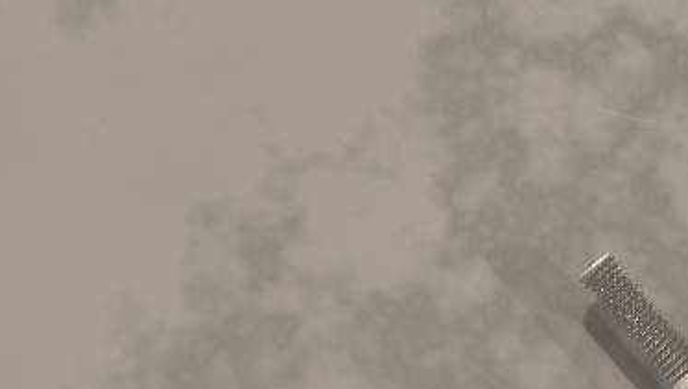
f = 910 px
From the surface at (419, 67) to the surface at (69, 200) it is 7 cm.
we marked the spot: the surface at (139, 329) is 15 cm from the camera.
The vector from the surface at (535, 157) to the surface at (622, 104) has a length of 2 cm.
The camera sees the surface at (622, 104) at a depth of 16 cm.
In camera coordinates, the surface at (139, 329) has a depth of 15 cm.
